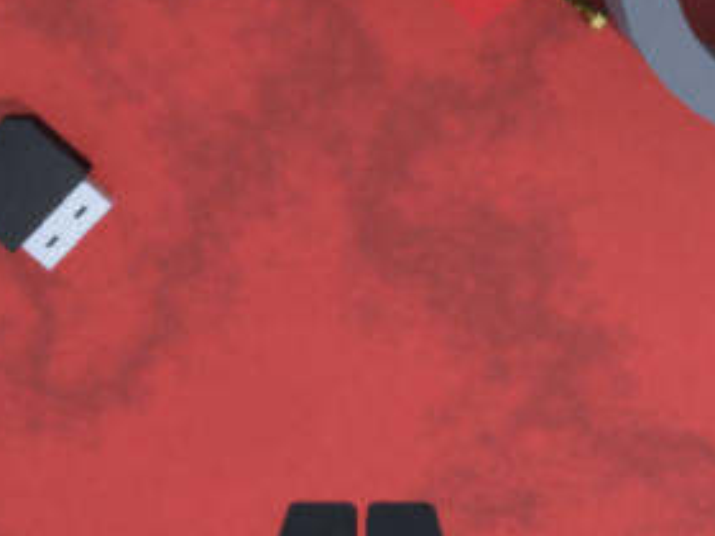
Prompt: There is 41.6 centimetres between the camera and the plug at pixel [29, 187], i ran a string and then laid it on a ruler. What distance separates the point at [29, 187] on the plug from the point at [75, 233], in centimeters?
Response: 2.4 centimetres.

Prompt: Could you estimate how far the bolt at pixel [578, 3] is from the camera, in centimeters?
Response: 38.3 centimetres.

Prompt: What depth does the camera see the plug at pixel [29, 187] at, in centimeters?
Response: 41.6 centimetres.

